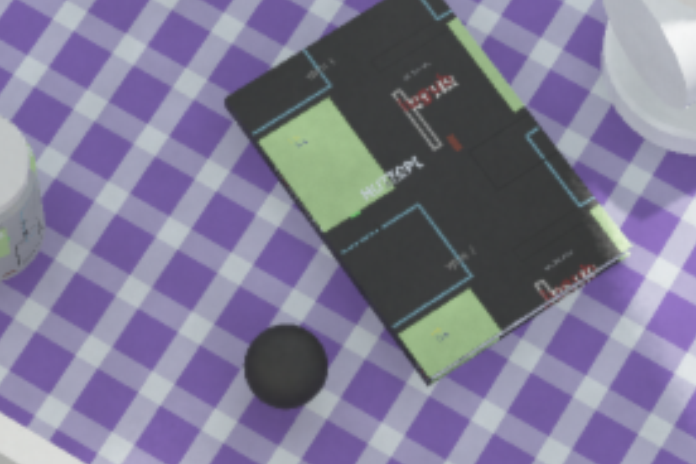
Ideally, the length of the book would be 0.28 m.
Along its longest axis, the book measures 0.25 m.
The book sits 2.63 m from the camera.
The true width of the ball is 0.05 m.
